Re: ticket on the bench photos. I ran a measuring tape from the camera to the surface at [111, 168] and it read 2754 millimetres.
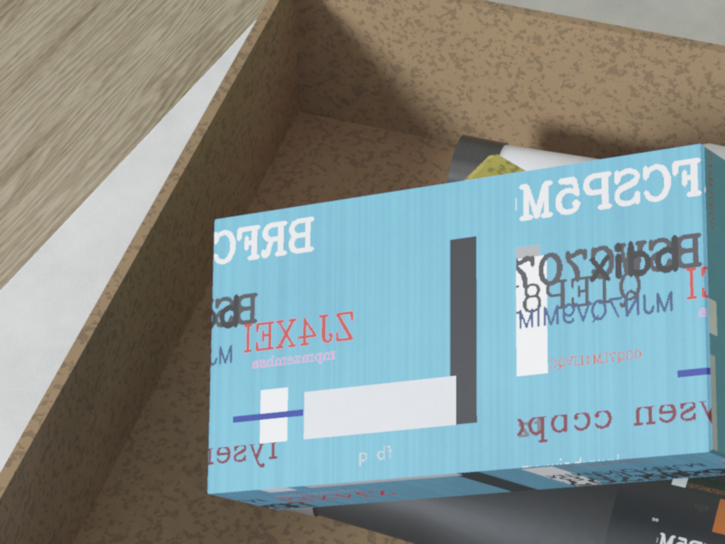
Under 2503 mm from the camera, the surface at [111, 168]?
no
